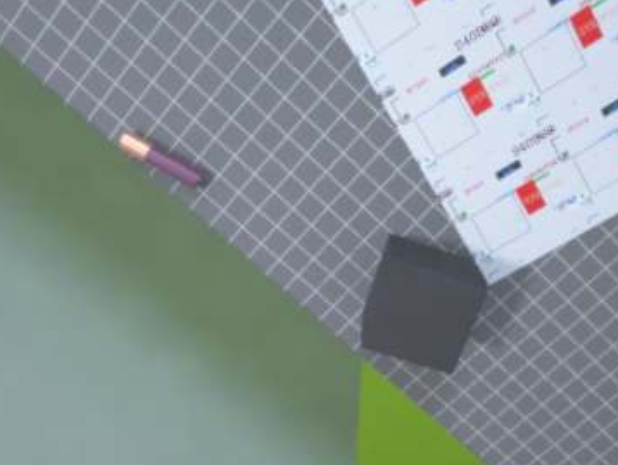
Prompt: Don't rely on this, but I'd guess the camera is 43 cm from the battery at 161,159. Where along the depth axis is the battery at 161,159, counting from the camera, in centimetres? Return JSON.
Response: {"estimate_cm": 32.1}

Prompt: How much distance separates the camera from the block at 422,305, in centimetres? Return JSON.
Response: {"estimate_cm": 28.3}

